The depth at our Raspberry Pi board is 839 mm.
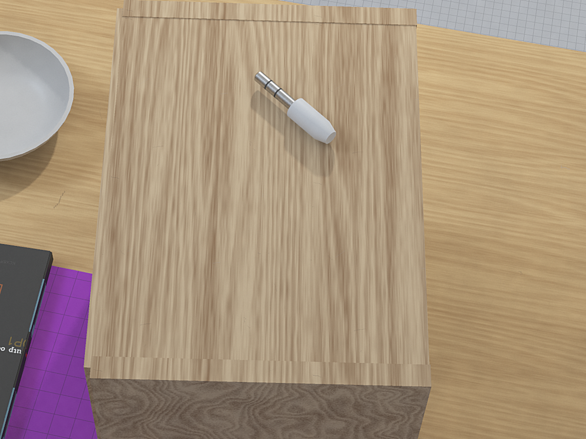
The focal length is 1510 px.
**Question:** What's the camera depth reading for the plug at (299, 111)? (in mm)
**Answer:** Approximately 815 mm.

